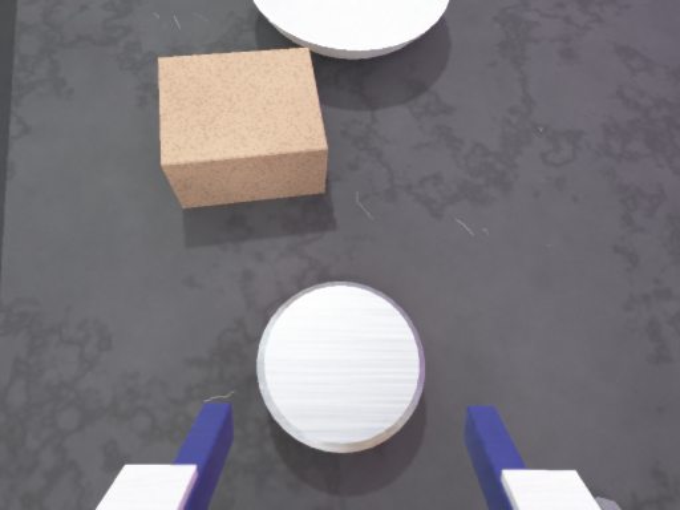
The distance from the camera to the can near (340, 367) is 22.5 cm.
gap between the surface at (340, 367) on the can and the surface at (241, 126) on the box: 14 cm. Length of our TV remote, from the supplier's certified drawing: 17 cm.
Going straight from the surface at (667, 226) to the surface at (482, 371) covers 16.8 cm.
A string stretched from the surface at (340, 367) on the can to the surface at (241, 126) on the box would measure 14 cm.
